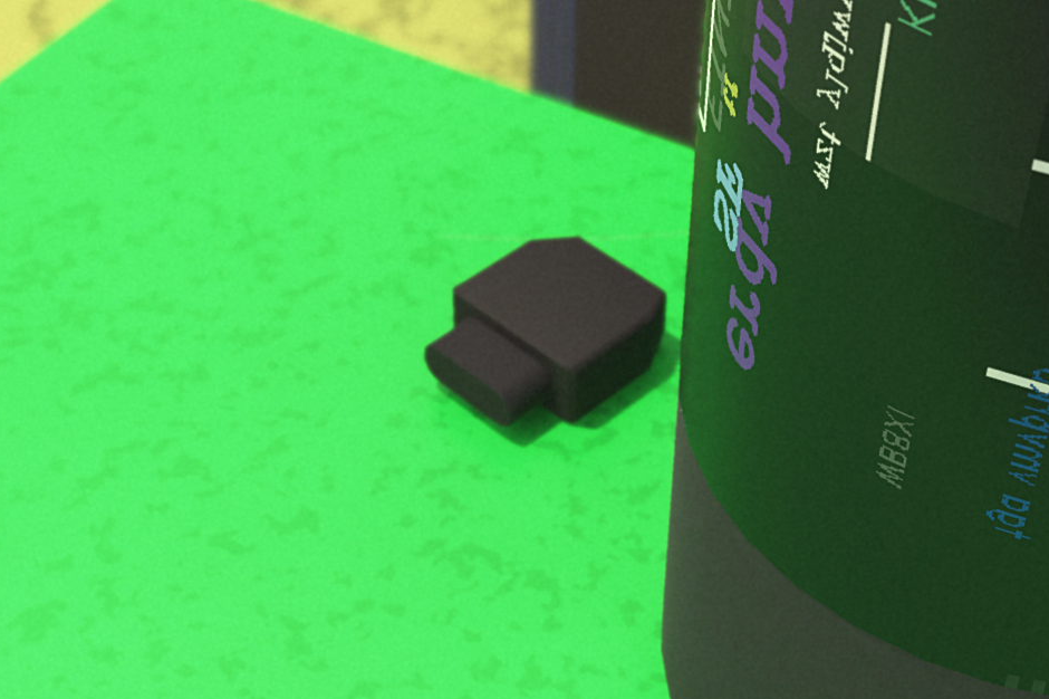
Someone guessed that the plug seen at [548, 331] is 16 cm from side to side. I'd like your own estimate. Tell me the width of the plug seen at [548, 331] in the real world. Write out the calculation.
Depth ≈ 24.9 cm
Edges: (463, 281), (626, 385)
Span in pixels = √((626 - 463)² + (385 - 281)²) = 193 px
Focal length ≈ 1960 px
Real span = depth · span in pixels / focal length = 24.9 · 193 / 1960 = 2.5 cm
